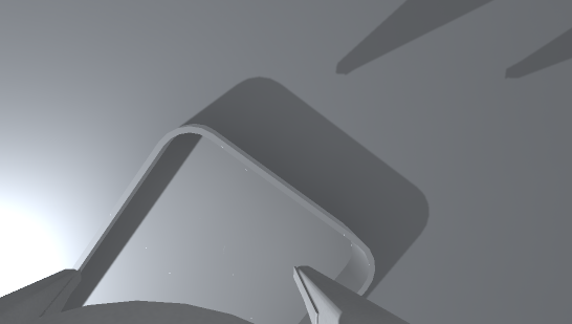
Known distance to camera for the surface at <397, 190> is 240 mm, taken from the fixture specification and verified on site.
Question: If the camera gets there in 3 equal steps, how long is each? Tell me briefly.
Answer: That would be 80 mm.

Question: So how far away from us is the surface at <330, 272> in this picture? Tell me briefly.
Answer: The depth of the surface at <330, 272> is 238 mm.

